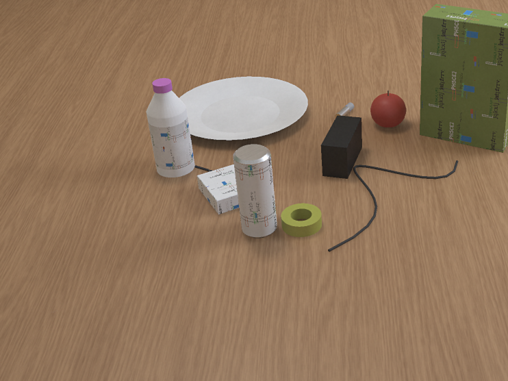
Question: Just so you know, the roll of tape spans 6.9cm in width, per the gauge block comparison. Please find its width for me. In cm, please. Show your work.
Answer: Real size = 6.9 cm, as given
No estimate is needed, so the answer is 6.9 cm.
